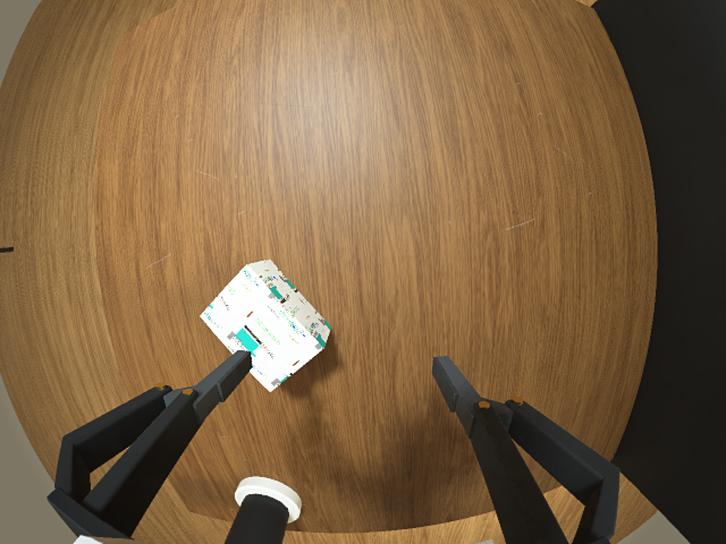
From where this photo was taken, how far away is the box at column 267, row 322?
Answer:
around 19.8 cm
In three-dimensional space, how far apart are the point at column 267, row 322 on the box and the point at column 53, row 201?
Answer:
around 203.7 cm
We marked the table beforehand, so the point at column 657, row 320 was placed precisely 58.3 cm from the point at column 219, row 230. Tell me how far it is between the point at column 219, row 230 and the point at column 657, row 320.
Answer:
58.3 cm
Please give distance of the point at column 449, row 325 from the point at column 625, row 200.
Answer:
around 28.8 cm
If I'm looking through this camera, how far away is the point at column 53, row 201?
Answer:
around 94 cm
